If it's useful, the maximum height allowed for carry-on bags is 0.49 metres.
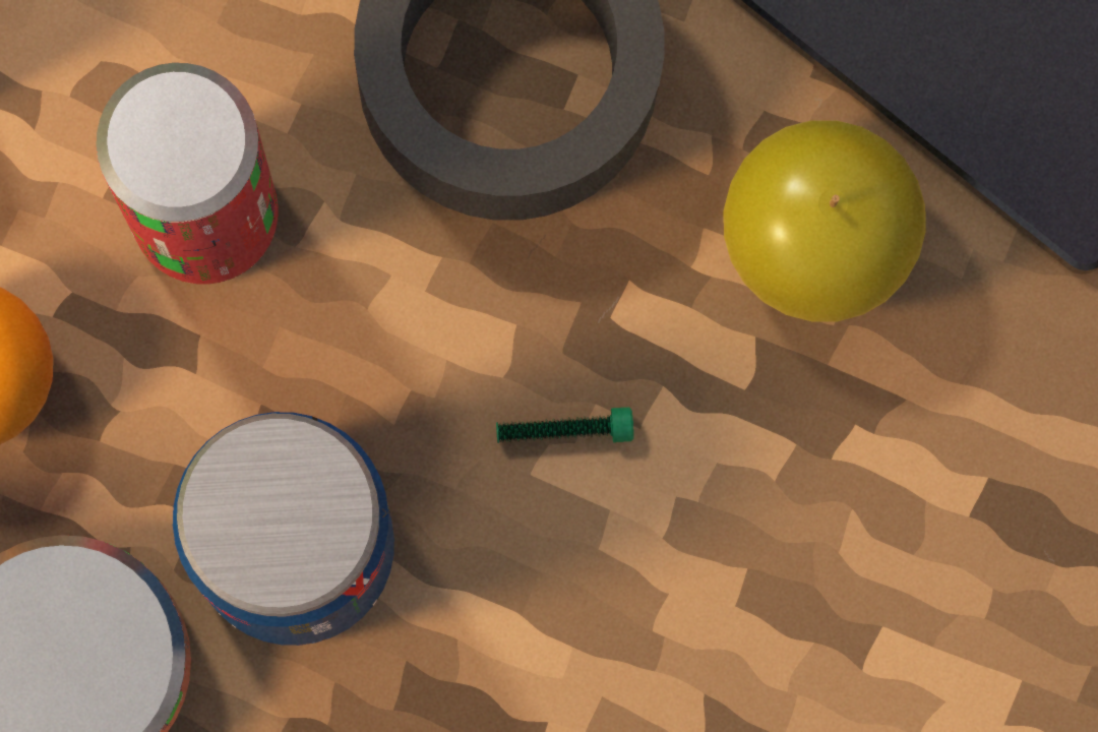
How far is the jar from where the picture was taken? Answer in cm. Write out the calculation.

Real size ≈ 7.2 cm
Edge pixels: (182, 563), (386, 495)
Size in the image = √((386 - 182)² + (563 - 495)²) = 215 px
Focal length ≈ 3780 px
Depth = focal length · real size / size in the image = 3780 · 7.2 / 215 = 126.6 cm
